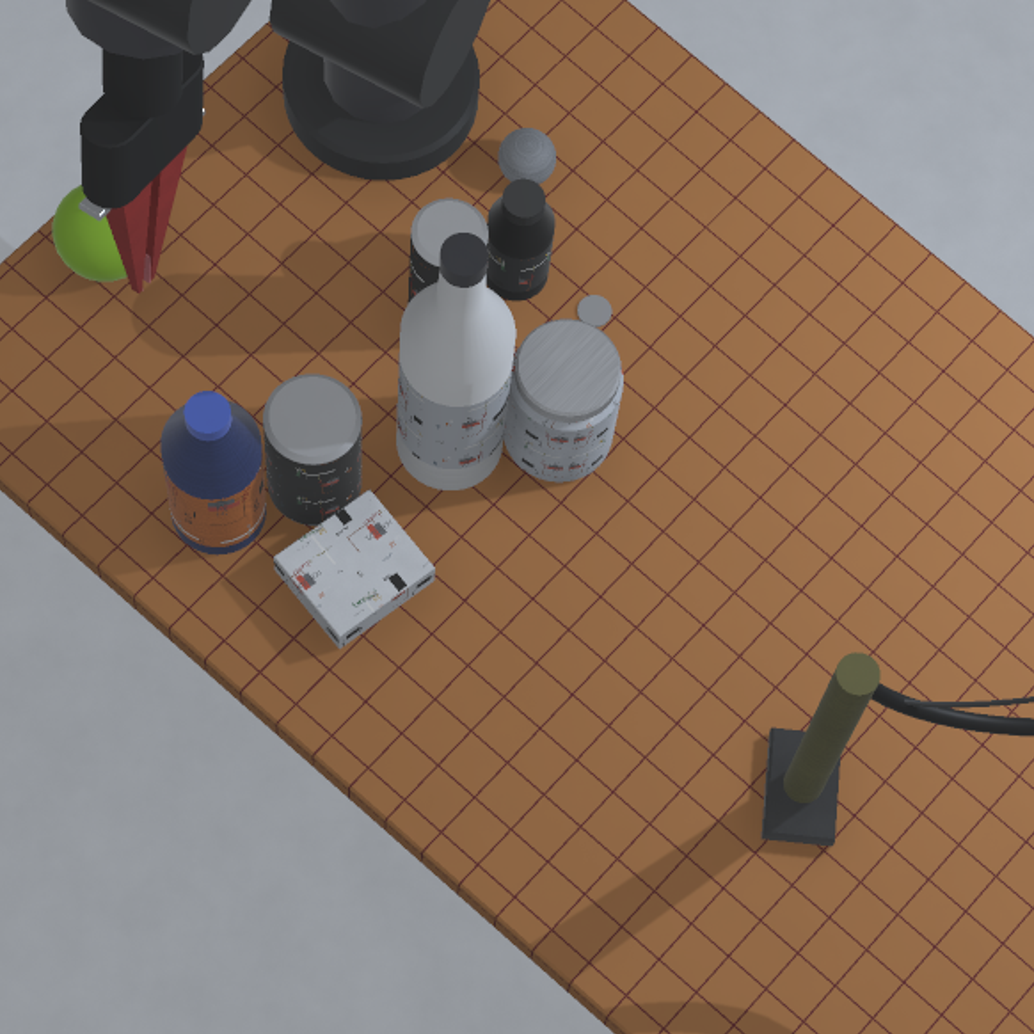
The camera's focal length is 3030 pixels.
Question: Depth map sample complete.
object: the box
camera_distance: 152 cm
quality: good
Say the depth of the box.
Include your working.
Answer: Distance from the camera ≈ 152.0 cm (given)
Answer: 152.0 cm
